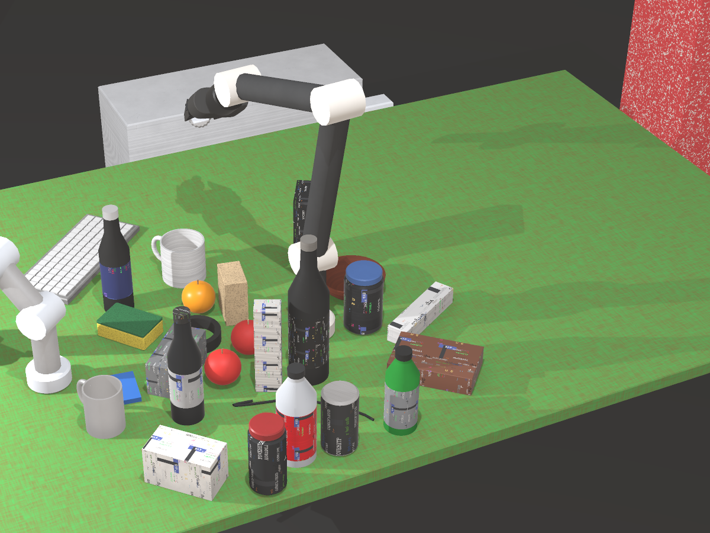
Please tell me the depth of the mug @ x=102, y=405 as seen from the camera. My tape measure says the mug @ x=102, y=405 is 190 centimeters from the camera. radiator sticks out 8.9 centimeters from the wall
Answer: 190 centimeters
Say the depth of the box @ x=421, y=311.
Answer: 215 centimeters
